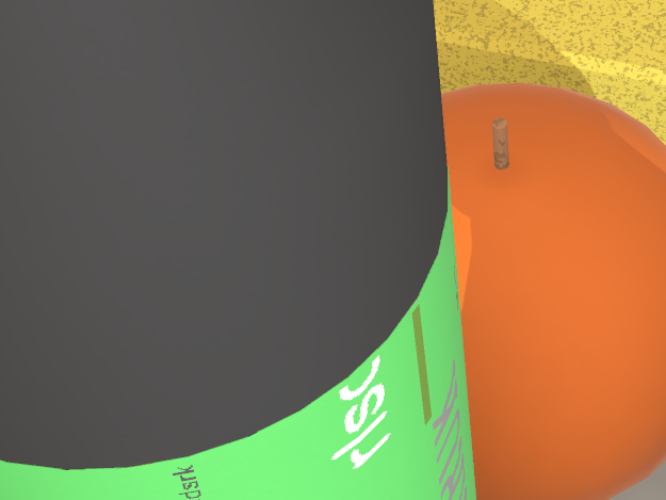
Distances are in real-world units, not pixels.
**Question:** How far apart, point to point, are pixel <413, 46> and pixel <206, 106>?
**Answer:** 2.8 centimeters.

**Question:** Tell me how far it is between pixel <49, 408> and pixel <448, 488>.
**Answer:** 7.1 centimeters.

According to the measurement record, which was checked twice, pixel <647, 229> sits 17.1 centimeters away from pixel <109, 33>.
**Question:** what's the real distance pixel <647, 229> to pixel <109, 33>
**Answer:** 17.1 centimeters.

